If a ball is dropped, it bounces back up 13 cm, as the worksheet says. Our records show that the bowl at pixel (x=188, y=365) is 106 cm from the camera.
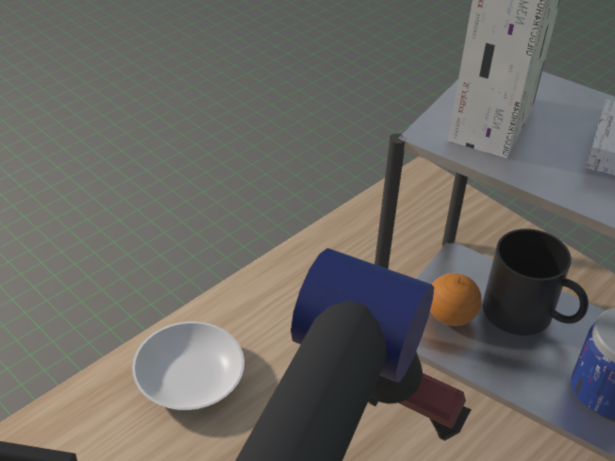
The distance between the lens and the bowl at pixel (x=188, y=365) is 106 cm.
